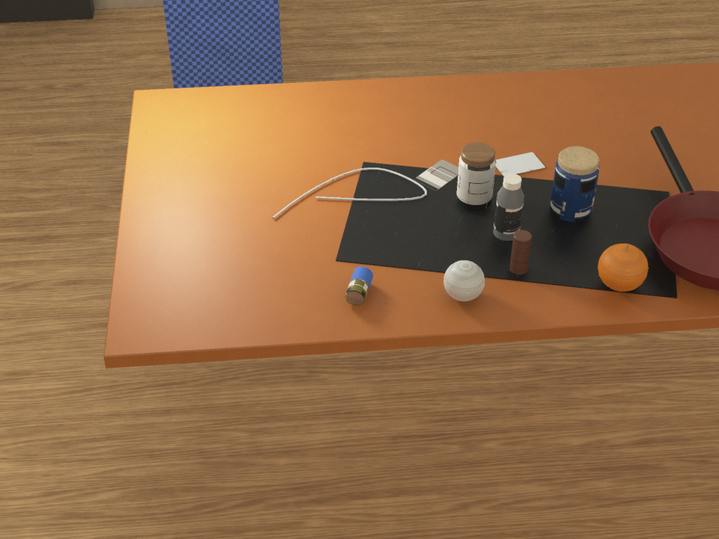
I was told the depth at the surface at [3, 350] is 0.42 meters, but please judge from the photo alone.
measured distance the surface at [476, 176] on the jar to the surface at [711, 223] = 0.43 meters
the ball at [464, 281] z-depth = 1.75 meters
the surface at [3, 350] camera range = 2.93 meters
